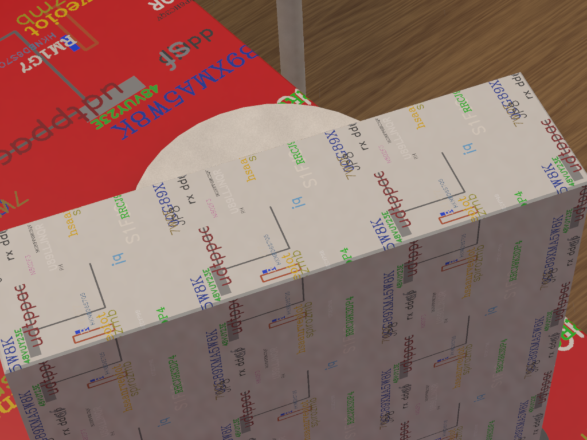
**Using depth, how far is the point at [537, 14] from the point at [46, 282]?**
59.4 in

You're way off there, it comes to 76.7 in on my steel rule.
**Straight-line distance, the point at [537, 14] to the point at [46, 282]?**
76.7 in

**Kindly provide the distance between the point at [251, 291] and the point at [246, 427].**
4.3 in

